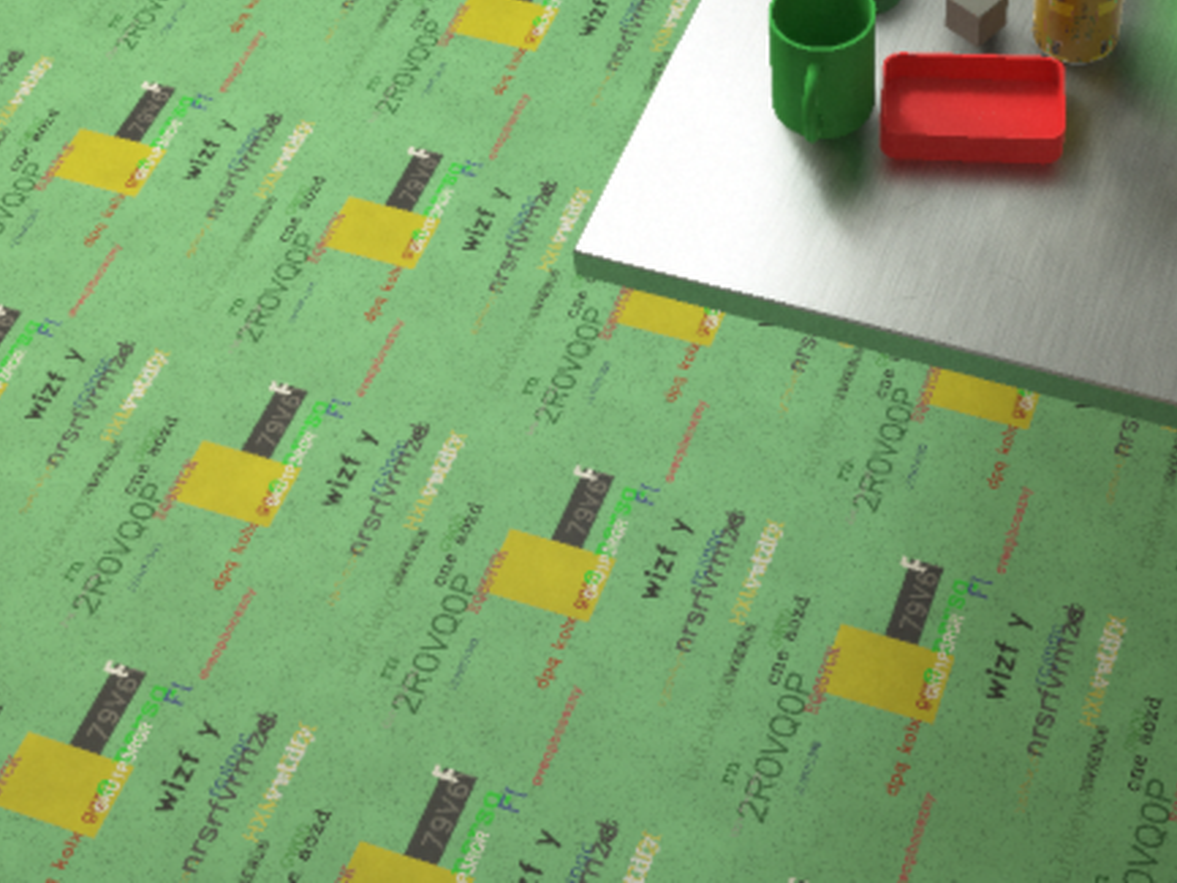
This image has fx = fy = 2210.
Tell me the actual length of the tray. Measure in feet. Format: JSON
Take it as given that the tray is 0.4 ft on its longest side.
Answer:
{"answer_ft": 0.4}
